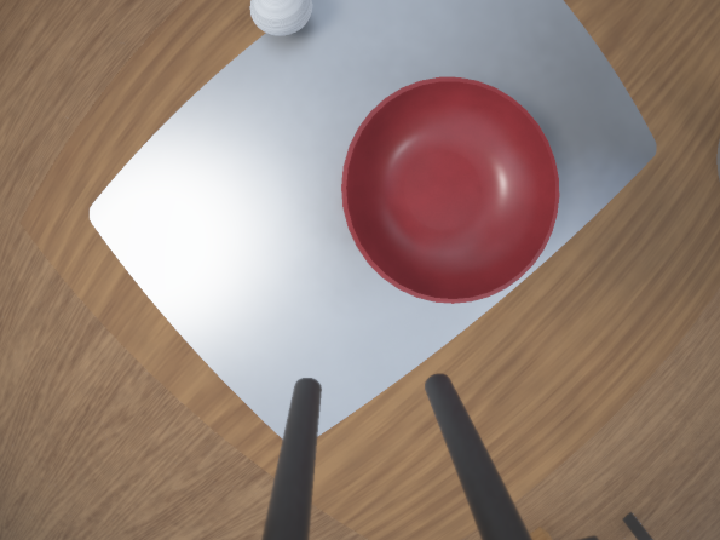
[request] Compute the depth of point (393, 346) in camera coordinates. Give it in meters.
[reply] around 0.3 meters
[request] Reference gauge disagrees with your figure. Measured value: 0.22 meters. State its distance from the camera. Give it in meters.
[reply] 0.22 meters
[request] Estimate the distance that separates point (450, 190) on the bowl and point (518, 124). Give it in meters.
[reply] around 0.05 meters
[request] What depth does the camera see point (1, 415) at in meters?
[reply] around 0.847 meters
